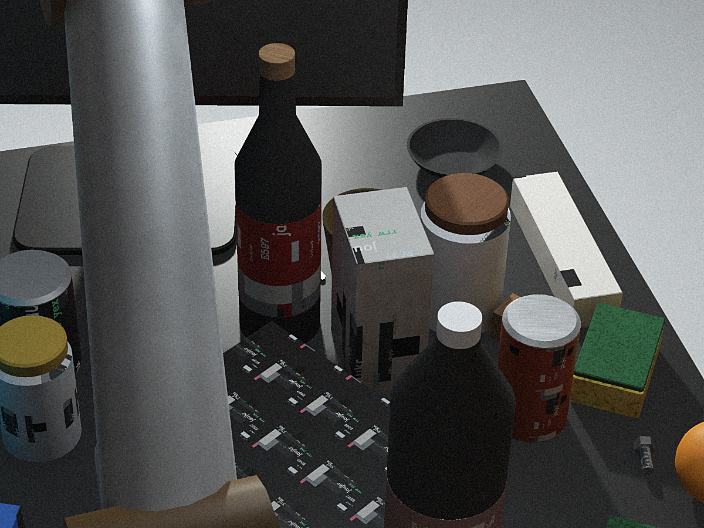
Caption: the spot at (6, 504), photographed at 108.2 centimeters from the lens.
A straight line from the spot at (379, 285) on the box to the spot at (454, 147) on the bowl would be 32.4 centimeters long.
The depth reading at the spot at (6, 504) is 108.2 centimeters.
